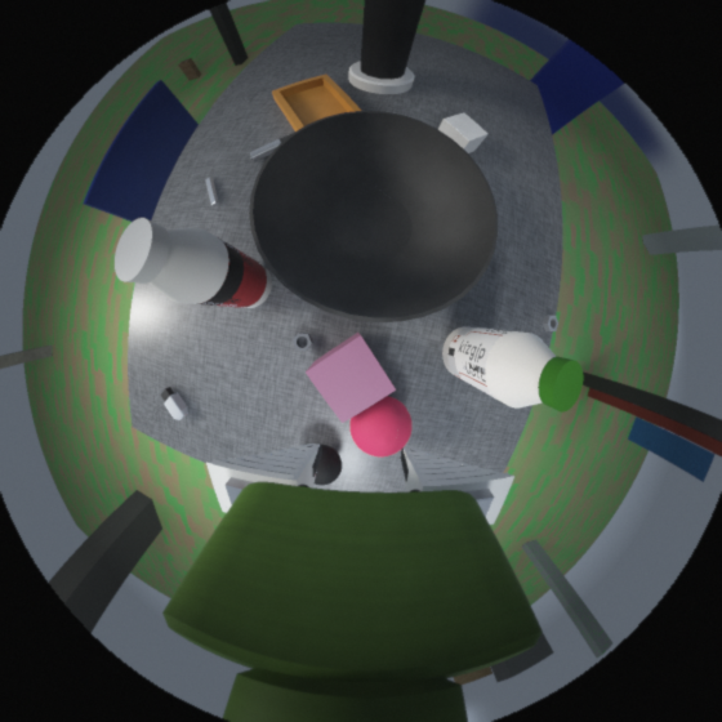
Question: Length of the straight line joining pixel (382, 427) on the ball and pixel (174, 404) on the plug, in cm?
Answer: Between pixel (382, 427) on the ball and pixel (174, 404) on the plug, the distance is 23.1cm.

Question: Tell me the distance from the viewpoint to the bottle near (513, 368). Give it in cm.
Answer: The bottle near (513, 368) is at a depth of 12.6cm.

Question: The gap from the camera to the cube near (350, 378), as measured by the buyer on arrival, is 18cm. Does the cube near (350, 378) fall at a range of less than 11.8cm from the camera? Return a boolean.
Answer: false

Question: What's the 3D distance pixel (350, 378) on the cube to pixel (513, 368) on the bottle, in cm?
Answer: The direct distance between pixel (350, 378) on the cube and pixel (513, 368) on the bottle works out to 11.6cm.

